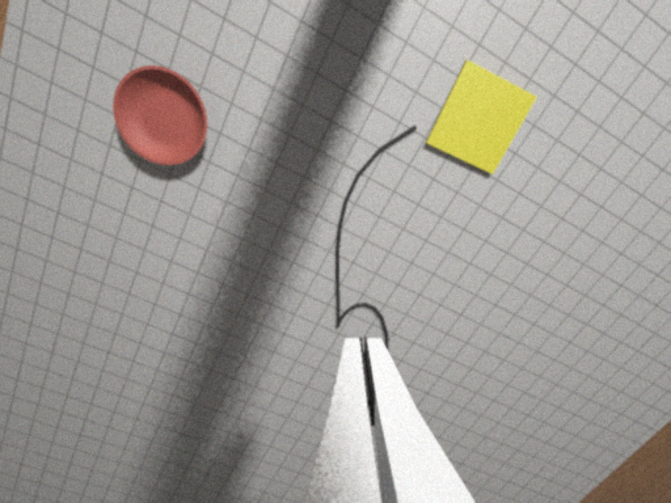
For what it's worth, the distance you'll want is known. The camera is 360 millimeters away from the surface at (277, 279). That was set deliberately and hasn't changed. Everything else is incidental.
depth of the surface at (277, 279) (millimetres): 360
